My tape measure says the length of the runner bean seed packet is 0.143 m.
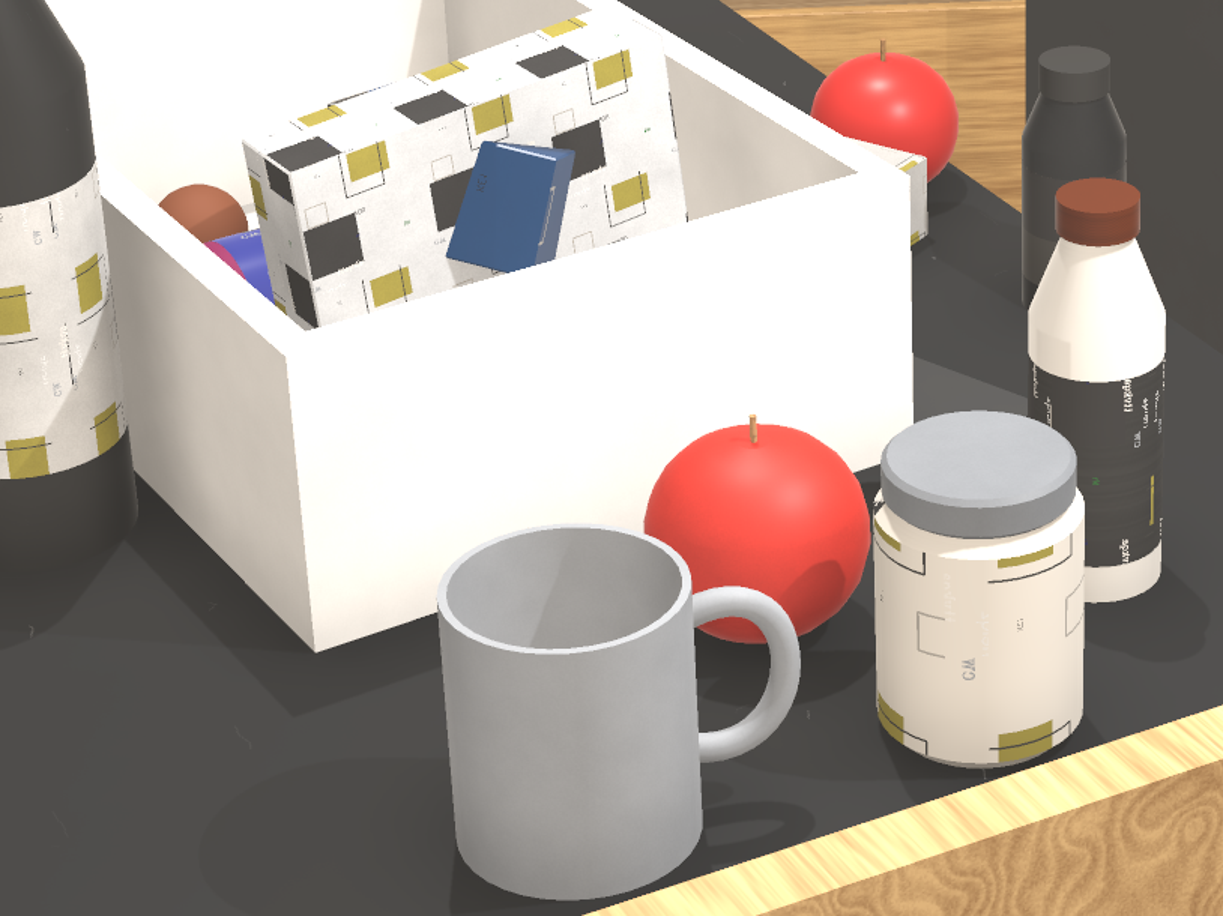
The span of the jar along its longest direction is 0.12 m.
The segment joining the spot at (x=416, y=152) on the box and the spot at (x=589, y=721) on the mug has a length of 0.295 m.
